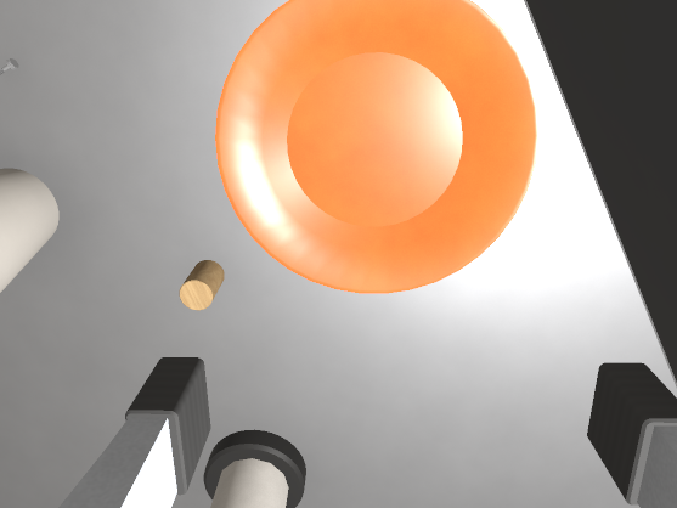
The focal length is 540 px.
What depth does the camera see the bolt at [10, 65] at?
36.1 cm.
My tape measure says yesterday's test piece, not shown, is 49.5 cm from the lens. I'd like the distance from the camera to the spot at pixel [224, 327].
44.3 cm.
